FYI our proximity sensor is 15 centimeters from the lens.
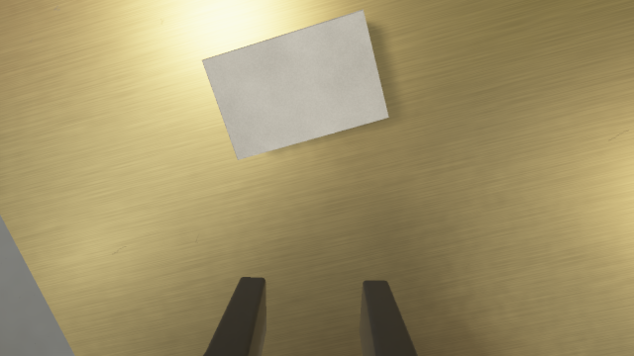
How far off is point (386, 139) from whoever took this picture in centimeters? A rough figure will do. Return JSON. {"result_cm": 26}
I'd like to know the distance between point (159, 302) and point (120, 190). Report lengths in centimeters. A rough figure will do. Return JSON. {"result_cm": 9}
